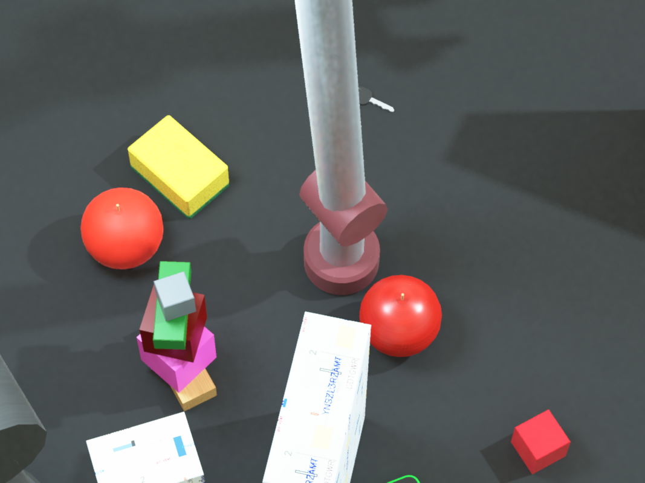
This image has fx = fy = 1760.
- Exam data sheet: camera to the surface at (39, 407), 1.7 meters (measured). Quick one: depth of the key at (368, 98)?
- 1.9 meters
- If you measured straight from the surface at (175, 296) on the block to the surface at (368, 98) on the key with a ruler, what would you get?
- 0.4 meters
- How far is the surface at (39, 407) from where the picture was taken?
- 1.7 meters
